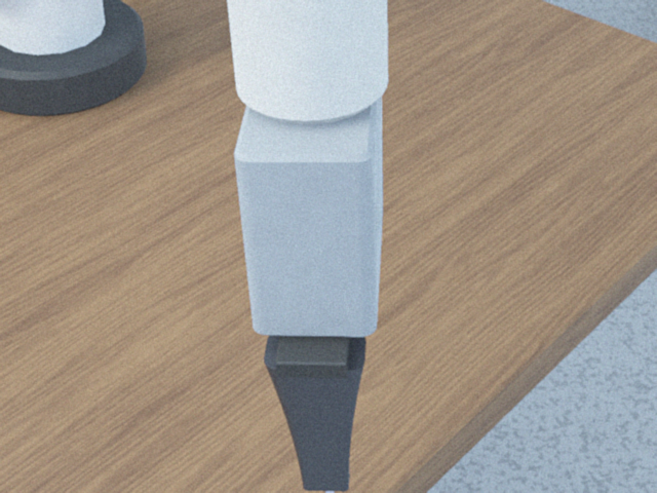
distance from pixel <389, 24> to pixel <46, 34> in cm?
27 centimeters
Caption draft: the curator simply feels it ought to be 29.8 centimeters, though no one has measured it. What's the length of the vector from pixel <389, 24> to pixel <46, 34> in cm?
27 centimeters
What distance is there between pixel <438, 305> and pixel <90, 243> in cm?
20.9 centimeters
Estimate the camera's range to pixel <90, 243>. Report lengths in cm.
65.3 centimeters
